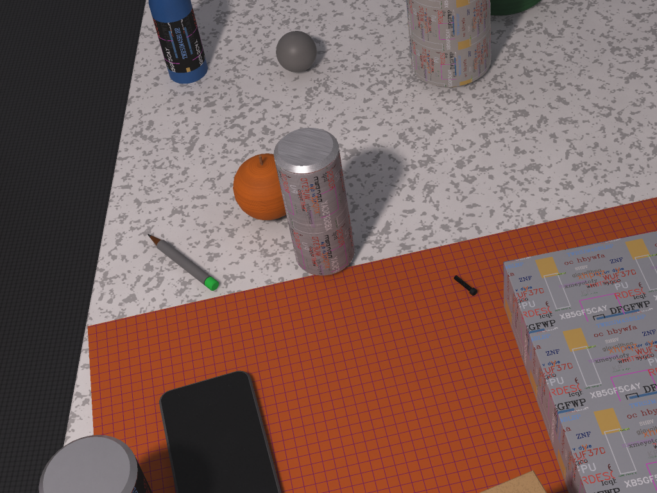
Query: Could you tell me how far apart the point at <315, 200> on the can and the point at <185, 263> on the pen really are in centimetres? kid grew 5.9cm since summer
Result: My estimate is 16cm.
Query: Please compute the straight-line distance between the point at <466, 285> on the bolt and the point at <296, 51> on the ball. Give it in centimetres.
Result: The distance is about 34cm.
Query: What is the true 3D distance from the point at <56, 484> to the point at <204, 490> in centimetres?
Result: It's about 14.5cm.
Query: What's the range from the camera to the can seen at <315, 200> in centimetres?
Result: Somewhere near 90.3cm.
